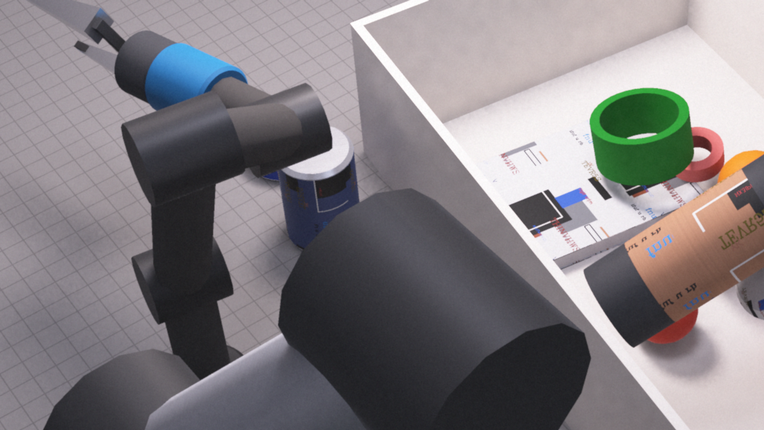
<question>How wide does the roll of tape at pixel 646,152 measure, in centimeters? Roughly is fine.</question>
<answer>9</answer>
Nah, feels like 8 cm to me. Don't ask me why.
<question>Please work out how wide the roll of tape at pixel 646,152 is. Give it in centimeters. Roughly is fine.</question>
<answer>9</answer>
